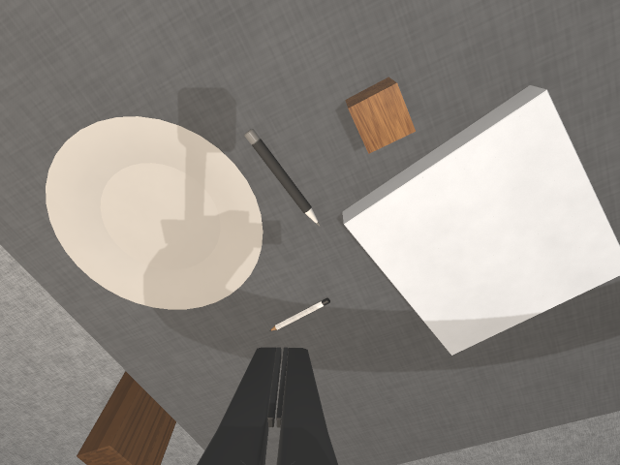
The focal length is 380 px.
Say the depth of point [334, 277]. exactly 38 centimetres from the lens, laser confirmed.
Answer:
38 centimetres
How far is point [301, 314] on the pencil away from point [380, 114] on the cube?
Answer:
about 22.1 centimetres
